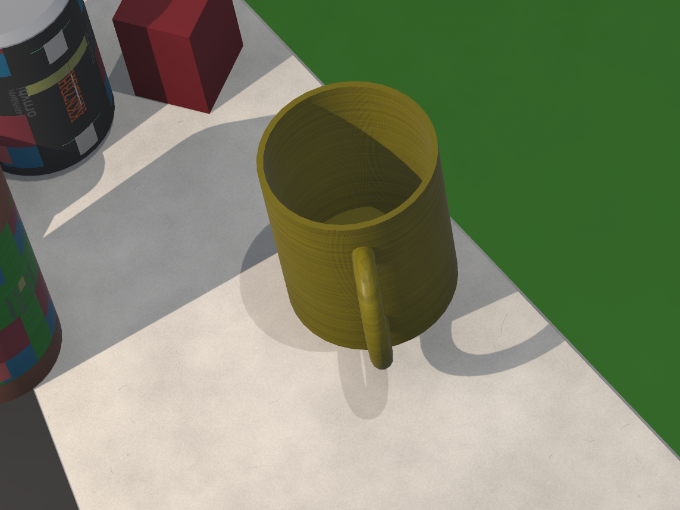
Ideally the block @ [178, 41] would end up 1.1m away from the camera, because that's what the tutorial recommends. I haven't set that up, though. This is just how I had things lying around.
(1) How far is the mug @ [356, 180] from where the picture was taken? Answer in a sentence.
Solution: It's roughly 1.35m from the lens.
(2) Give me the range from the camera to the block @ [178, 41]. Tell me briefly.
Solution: 1.37m or so.
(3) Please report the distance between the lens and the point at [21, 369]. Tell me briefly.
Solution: Estimated at 1.32m.
